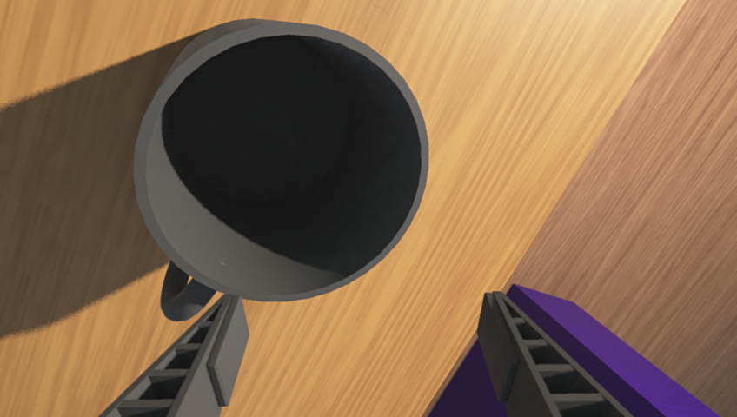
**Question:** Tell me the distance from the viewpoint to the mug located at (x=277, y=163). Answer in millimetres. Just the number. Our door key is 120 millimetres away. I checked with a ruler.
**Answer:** 212

